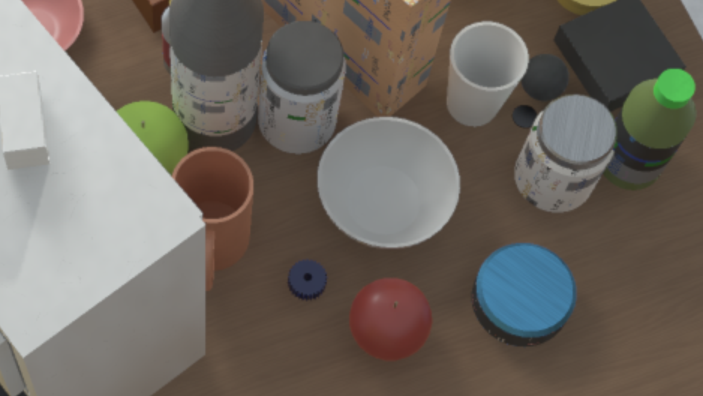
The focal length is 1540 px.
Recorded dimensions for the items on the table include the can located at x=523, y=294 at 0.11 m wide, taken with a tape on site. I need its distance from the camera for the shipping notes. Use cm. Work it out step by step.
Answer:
True size = 11.0 cm (given)
Endpoints: (478, 272), (568, 317)
Size in the image = sqrt((568 - 478)^2 + (317 - 272)^2) = 101 px
Distance = focal length * true size / size in the image = 1540 * 11.0 / 101 = 167.7 cm
